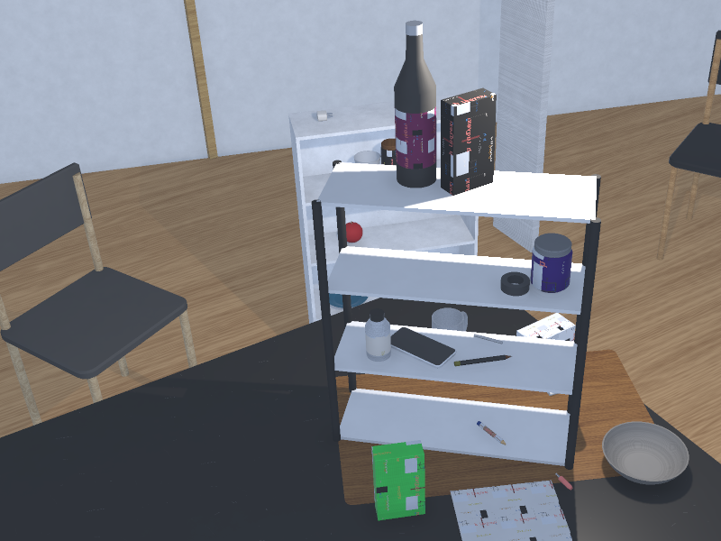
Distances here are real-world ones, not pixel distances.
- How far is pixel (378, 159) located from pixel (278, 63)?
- Approximately 1.84 m
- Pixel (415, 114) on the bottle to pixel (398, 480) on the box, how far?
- Approximately 0.69 m
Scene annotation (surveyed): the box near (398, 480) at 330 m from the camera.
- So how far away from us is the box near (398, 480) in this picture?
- About 1.74 m, going by the photo. Is 330 m a typo?
